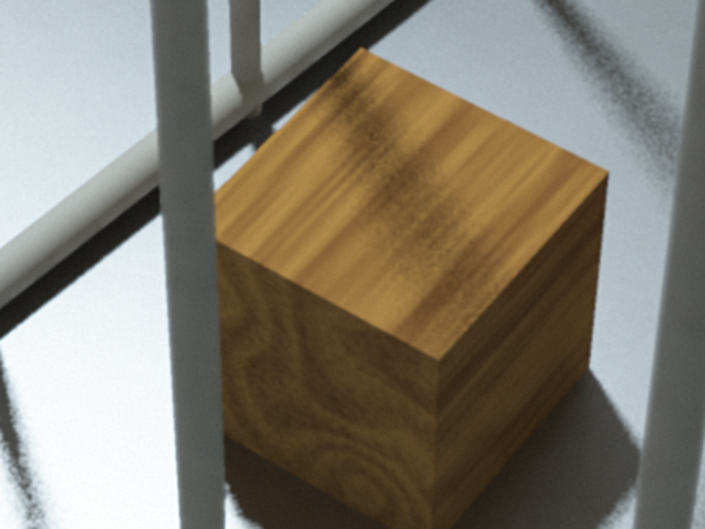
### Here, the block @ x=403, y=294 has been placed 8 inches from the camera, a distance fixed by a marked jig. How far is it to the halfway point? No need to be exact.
4 inches

